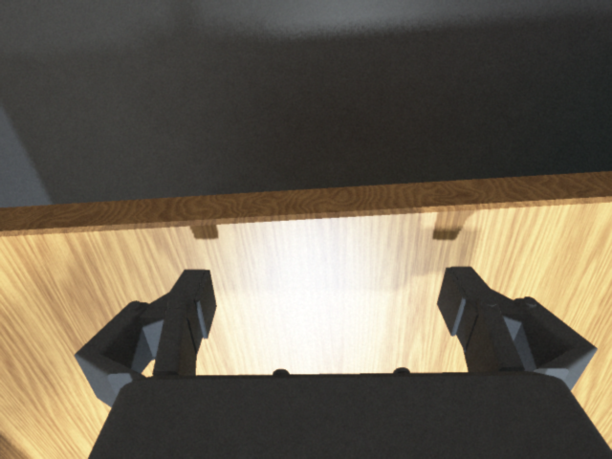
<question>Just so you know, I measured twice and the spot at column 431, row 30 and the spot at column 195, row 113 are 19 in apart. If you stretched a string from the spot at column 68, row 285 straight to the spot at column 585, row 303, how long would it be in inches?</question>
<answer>Straight line: 11 in.</answer>
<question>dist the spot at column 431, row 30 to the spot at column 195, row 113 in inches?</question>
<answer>No need to estimate: it's 19 in.</answer>
